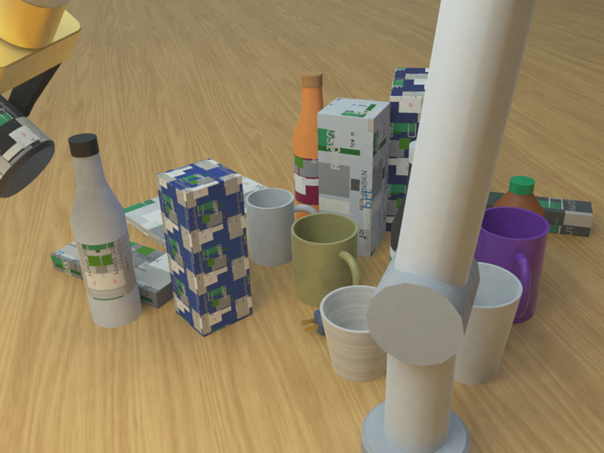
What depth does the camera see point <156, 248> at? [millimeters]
949 mm
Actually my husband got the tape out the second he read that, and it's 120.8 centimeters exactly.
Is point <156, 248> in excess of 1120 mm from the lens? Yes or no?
yes
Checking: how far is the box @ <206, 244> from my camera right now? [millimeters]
906 mm
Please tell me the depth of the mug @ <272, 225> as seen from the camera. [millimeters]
1101 mm
